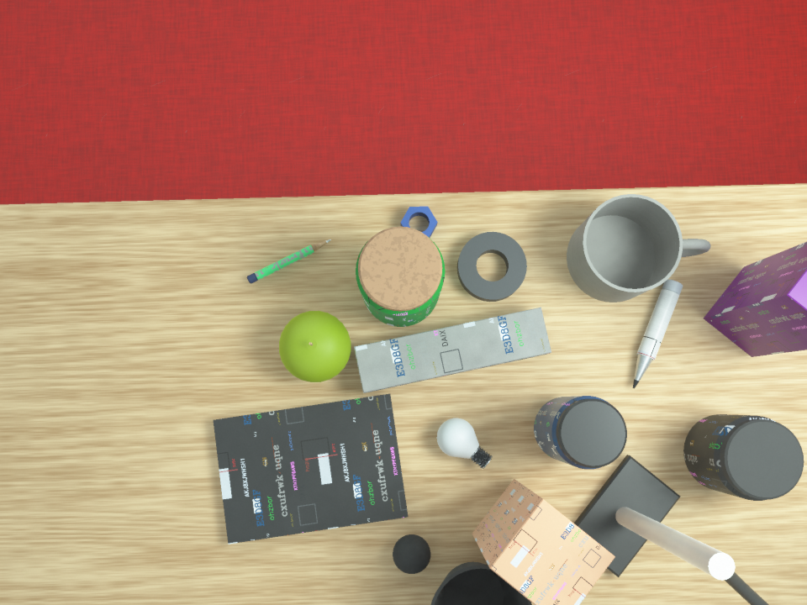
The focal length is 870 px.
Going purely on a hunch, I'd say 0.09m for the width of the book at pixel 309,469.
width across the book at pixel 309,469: 0.12m
